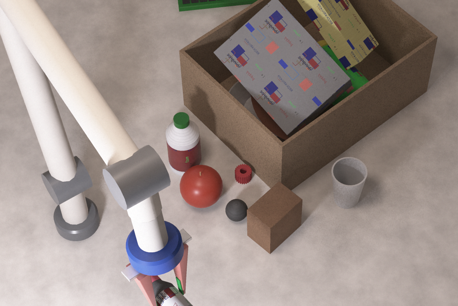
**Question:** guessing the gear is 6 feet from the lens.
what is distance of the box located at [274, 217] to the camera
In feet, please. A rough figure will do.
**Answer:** 7

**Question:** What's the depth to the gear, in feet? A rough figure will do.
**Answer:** 7

